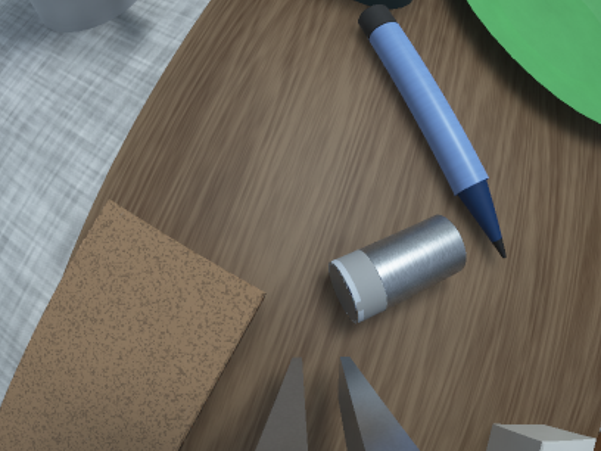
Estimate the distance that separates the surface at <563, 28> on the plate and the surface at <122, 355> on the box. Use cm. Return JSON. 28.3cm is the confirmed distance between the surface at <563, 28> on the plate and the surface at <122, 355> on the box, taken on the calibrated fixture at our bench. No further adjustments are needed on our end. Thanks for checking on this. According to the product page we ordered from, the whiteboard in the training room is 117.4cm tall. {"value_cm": 28.3}
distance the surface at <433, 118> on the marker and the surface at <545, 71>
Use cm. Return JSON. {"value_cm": 8.4}
